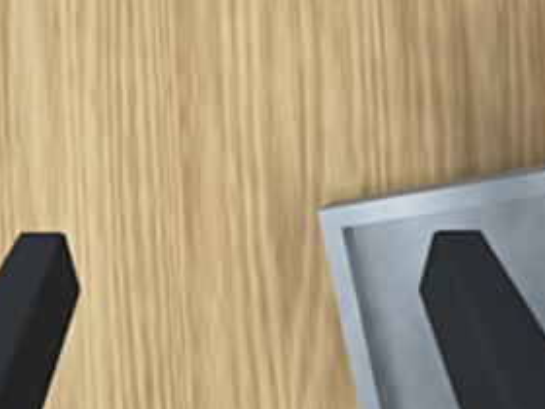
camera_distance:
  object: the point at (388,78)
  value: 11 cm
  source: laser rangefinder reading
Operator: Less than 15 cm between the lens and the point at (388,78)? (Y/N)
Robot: Y
